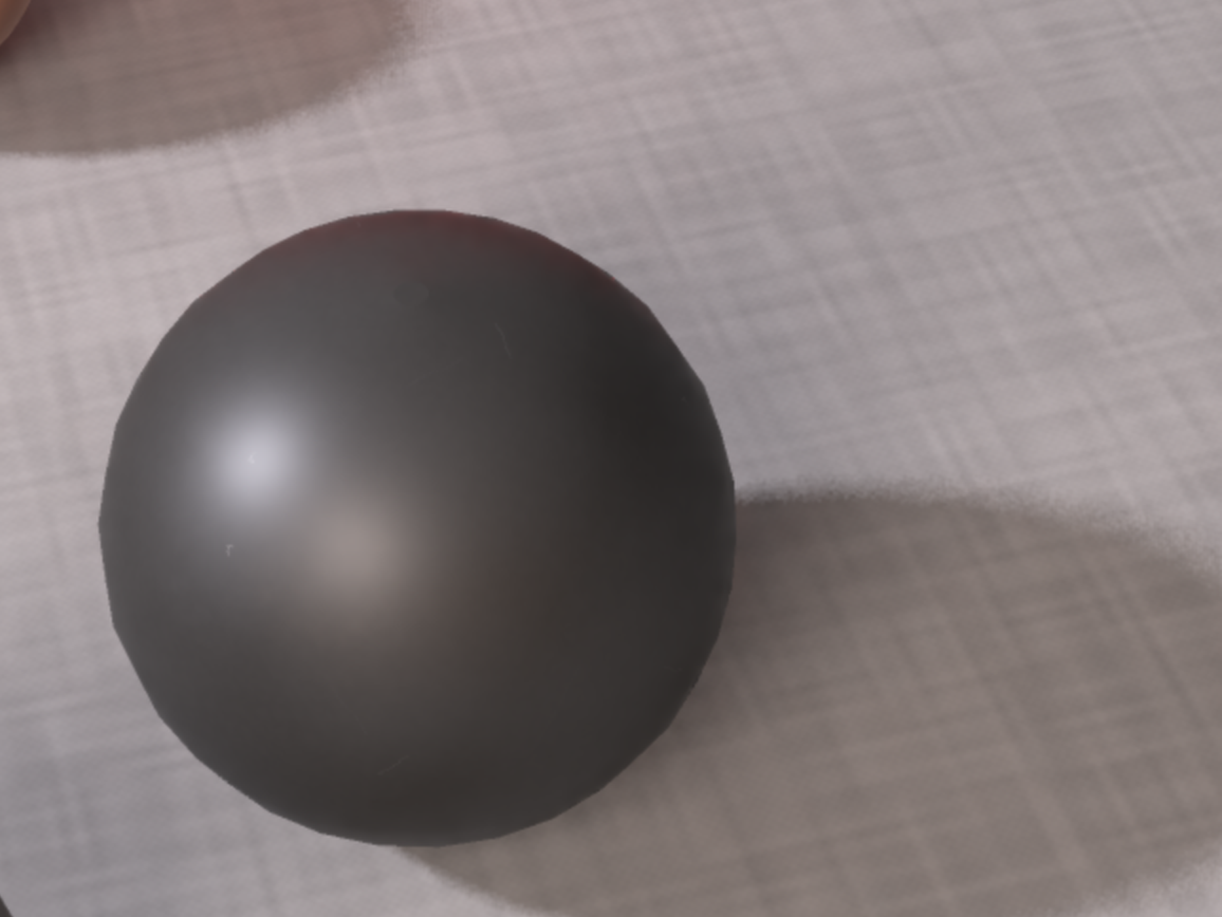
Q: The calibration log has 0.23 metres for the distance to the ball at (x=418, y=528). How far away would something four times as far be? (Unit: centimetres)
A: 92
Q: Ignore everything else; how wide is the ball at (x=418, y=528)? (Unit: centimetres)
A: 5
